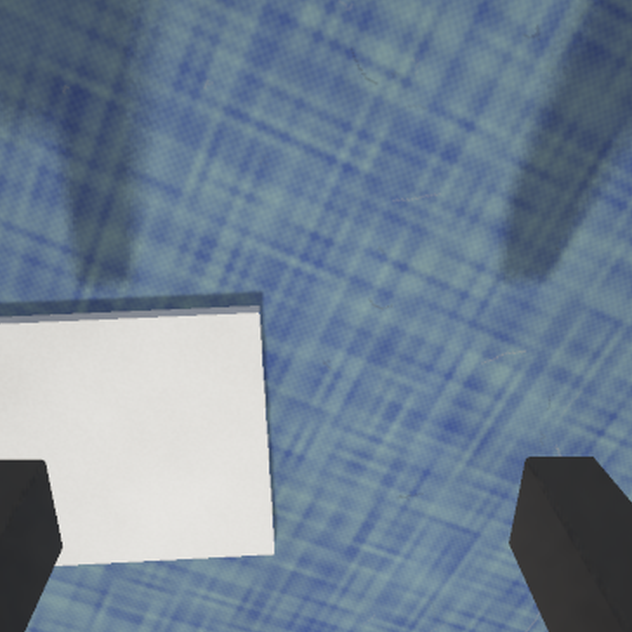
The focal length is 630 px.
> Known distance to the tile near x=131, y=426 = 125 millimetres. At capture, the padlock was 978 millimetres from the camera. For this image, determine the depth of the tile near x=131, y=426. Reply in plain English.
It's 125 millimetres away.
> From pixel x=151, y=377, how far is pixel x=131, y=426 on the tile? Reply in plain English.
Straight line: 12 millimetres.
